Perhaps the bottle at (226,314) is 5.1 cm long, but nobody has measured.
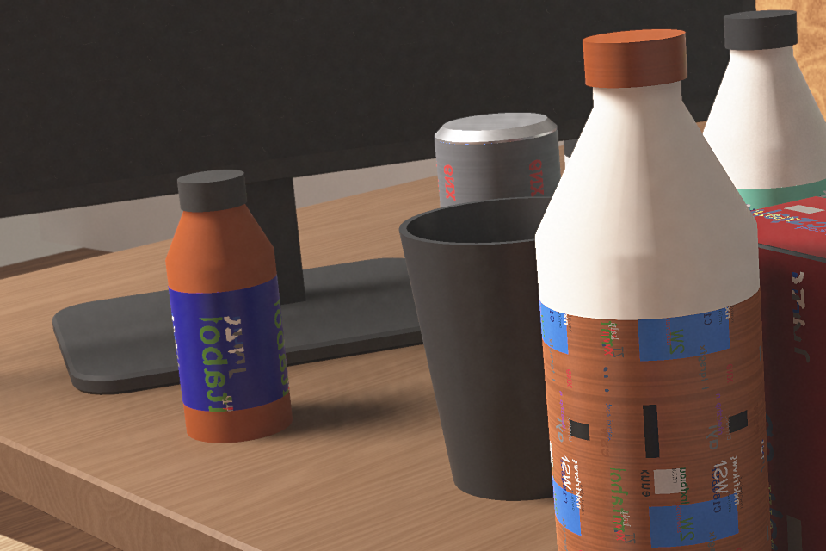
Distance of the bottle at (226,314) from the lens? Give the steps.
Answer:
Actual span: about 12.2 cm
Opposite edges: (209, 170), (241, 441)
Span in the image = sqrt((241 - 209)^2 + (441 - 170)^2) = 273 px
Focal length: about 1750 px
Distance = focal length * actual span / span in the image = 1750 * 12.2 / 273 = 78.2 cm
